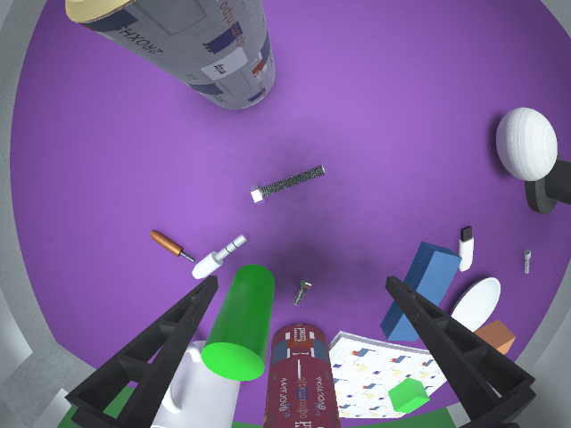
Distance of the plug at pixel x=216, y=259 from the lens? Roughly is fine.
The camera is 0.17 m from the plug at pixel x=216, y=259.

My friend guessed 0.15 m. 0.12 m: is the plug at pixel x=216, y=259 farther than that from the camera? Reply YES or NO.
YES.

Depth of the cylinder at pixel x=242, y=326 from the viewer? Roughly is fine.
0.11 m or so.

